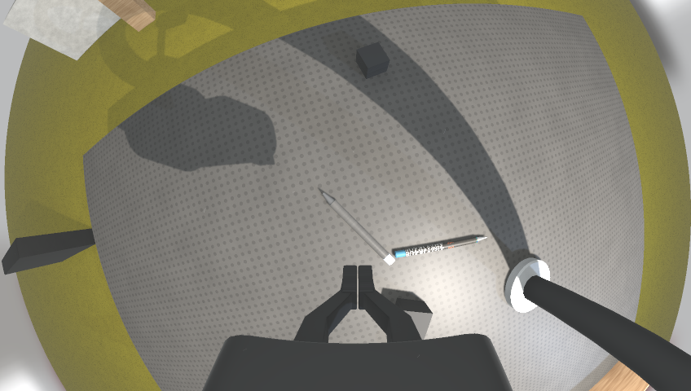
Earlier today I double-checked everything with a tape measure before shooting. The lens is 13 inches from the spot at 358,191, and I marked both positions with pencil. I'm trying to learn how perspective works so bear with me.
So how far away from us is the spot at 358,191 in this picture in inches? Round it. 13 inches
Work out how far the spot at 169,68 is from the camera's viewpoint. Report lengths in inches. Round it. 38 inches
